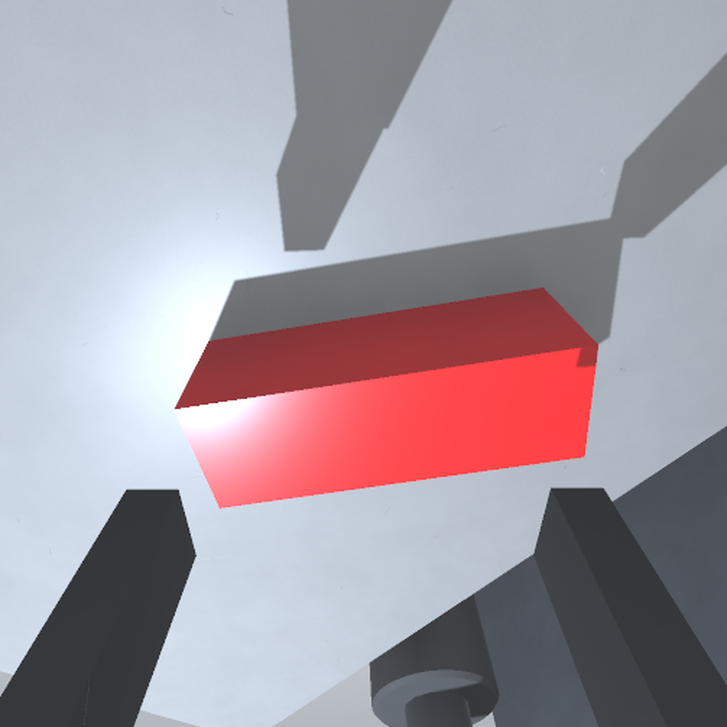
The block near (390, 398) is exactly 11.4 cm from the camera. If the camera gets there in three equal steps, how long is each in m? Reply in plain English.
It works out to 0.038 metres.
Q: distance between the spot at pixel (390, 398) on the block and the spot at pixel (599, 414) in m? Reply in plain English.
The Euclidean distance from the spot at pixel (390, 398) on the block to the spot at pixel (599, 414) measures 0.092 metres.
